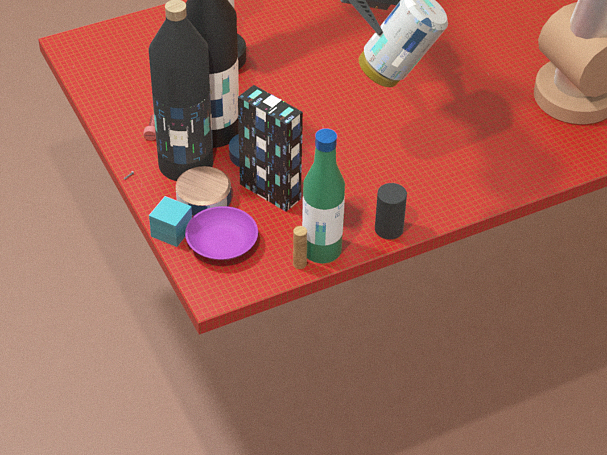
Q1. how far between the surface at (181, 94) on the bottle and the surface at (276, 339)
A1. 1.05 m

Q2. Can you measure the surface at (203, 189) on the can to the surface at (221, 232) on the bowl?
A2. 0.08 m

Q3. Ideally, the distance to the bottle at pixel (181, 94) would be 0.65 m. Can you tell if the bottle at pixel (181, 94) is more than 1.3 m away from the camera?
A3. Yes

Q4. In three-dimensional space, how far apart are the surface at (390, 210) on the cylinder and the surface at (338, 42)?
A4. 0.48 m

